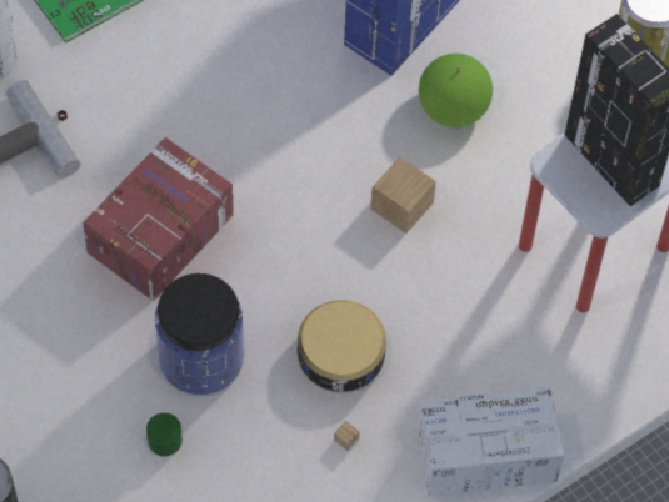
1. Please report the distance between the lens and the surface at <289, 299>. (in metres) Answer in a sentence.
The surface at <289, 299> sits about 2.34 m away.
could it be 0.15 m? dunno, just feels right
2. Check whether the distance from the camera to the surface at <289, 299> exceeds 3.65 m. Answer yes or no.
No
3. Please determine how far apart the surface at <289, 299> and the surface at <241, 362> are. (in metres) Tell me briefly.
About 0.09 m apart.
